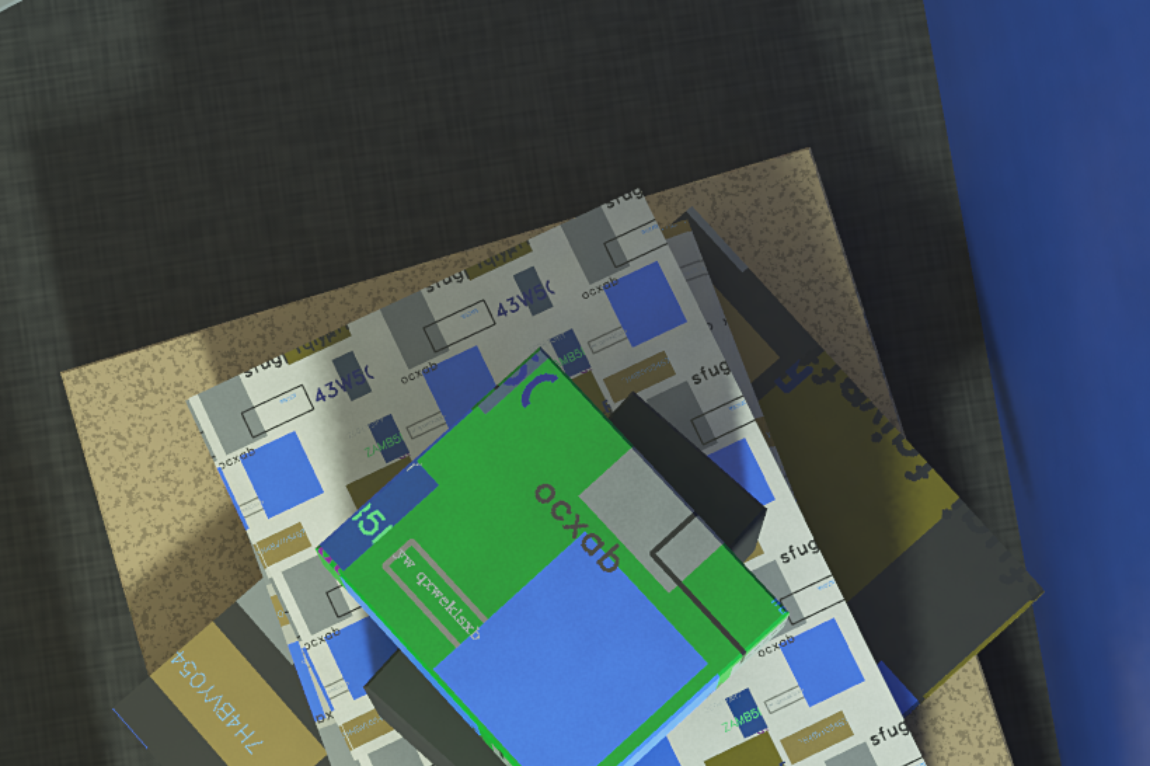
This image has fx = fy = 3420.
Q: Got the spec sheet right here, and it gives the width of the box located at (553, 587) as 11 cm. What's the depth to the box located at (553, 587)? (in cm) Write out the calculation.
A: Physical span ~ 11.0 cm (your figure)
Opposite edges: (426, 447), (678, 721)
Span in pixels = sqrt((678 - 426)**2 + (721 - 447)**2) = 372 px
Distance = focal length * physical span / span in pixels = 3420 * 11.0 / 372 = 101.1 cm
